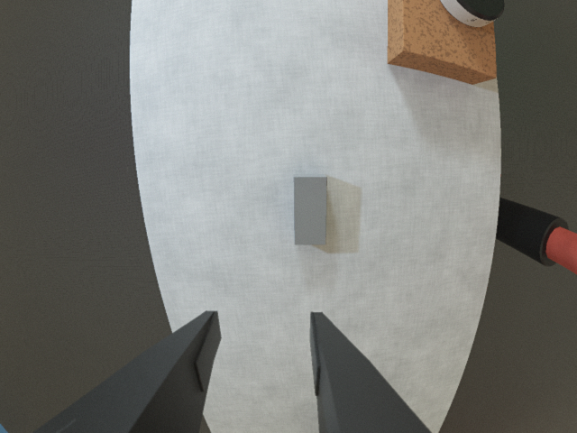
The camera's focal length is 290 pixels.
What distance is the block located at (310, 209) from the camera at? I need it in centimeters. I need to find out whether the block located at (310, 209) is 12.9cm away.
32.4cm

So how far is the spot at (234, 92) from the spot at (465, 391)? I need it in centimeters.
194.2cm

